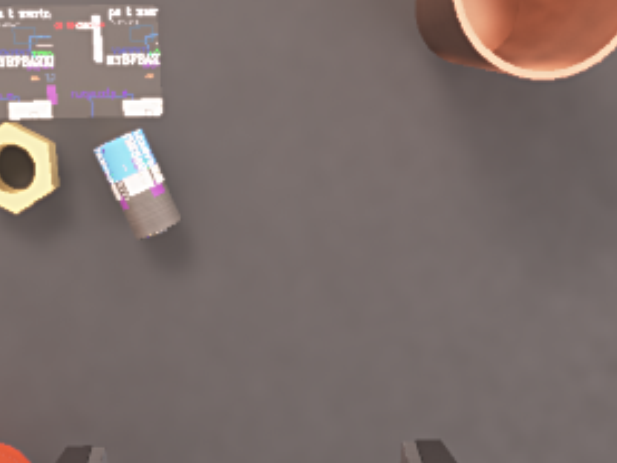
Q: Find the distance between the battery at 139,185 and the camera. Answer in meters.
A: 0.4m
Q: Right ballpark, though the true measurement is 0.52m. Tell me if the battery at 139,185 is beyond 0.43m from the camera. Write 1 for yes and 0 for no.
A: 1
